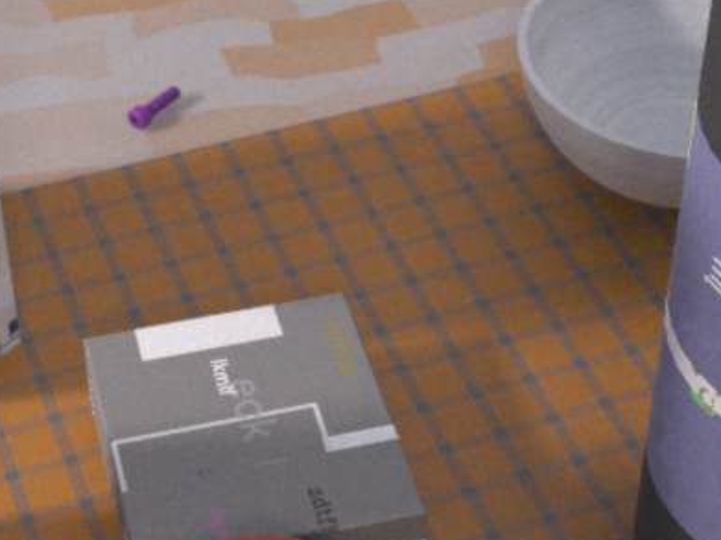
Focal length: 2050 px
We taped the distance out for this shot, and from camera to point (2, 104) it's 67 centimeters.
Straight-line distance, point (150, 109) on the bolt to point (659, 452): 23.6 centimeters.
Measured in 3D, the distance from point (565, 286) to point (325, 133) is 10.1 centimeters.
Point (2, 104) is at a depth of 67 centimeters.
